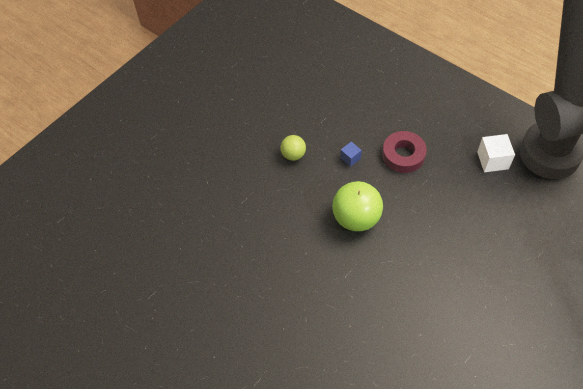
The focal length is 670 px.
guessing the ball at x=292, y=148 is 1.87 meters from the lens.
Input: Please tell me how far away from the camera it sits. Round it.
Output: Roughly 1.04 meters
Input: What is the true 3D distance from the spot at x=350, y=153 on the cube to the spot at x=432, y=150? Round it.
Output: Roughly 0.14 meters
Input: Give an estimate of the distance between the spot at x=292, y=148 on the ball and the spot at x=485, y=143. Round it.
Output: Roughly 0.29 meters
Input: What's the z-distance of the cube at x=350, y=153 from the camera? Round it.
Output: Roughly 1.05 meters
